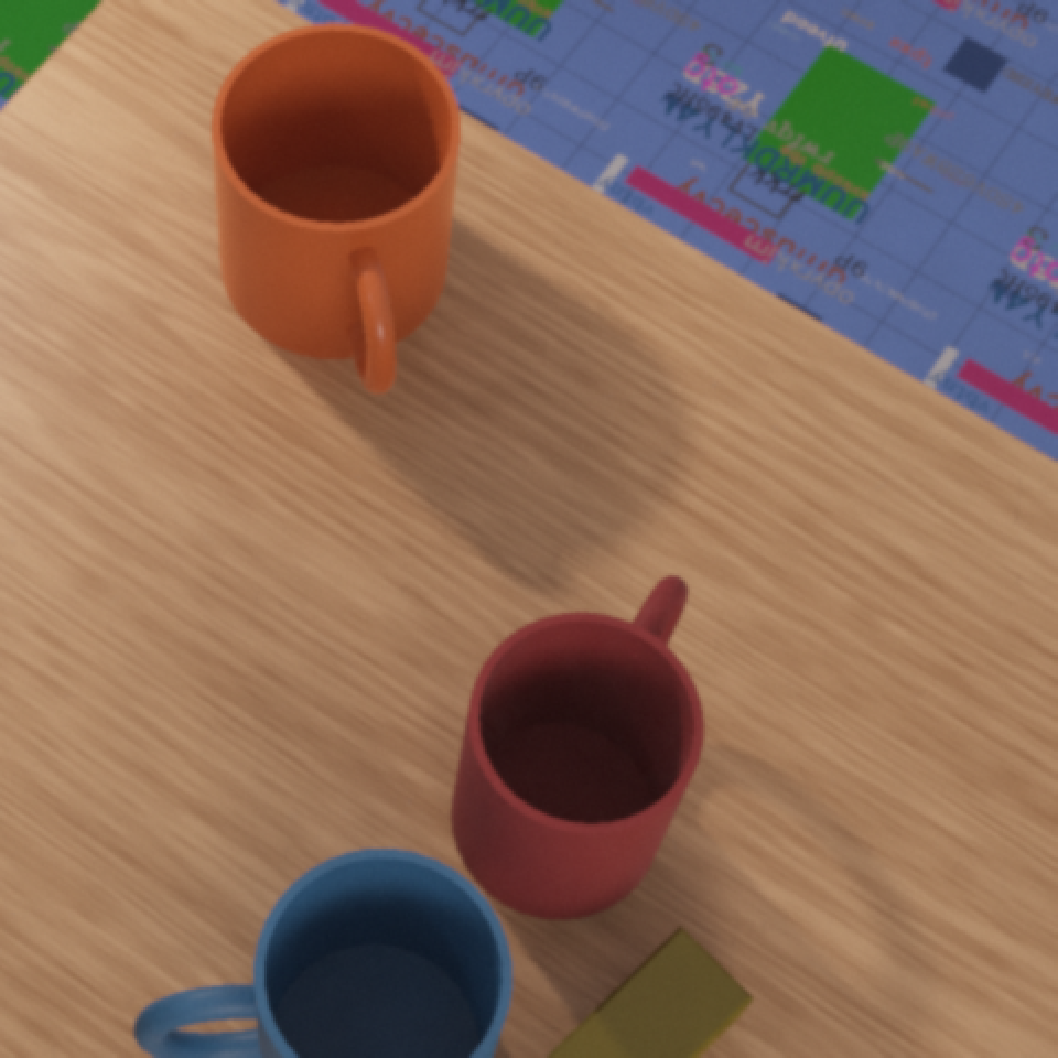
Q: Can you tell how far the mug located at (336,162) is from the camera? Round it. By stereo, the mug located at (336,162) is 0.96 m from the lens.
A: 0.96 m
